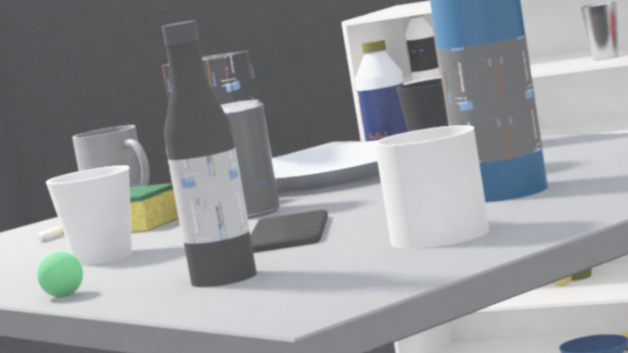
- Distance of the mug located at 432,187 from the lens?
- about 5 feet
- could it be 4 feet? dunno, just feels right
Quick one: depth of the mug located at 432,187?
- about 5 feet
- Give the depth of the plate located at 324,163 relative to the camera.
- about 7 feet
